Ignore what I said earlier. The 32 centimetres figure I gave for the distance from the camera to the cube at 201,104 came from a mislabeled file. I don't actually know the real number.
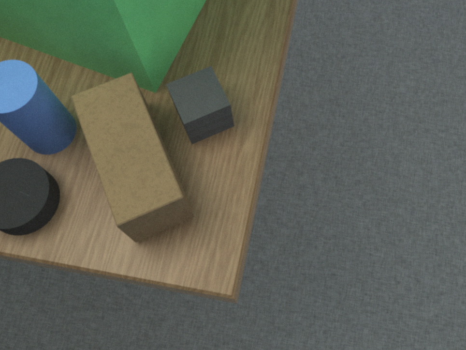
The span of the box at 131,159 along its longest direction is 10.2 centimetres.
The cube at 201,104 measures 3.3 centimetres across.
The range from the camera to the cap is 33.4 centimetres.
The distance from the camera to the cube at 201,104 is 34 centimetres.
